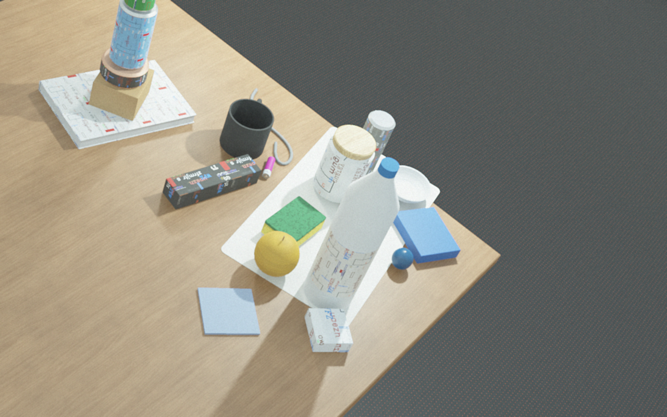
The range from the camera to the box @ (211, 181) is 1.8 m.
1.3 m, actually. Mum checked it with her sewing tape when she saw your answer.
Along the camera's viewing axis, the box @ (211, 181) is 1.3 m out.
